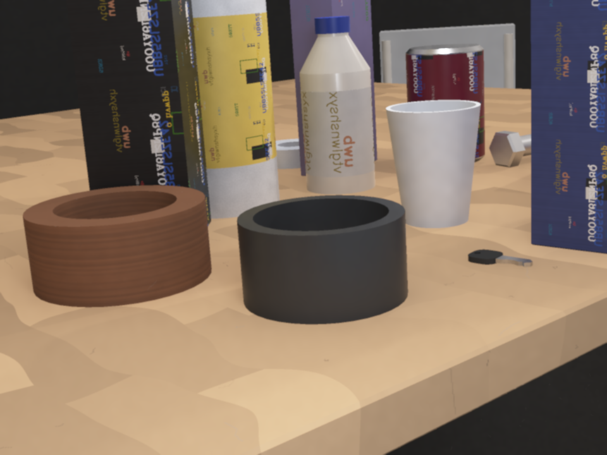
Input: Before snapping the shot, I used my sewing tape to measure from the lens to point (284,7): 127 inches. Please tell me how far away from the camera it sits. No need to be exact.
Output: 127 inches
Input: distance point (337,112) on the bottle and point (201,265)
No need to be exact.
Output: 8 inches
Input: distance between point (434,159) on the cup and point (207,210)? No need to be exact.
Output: 6 inches
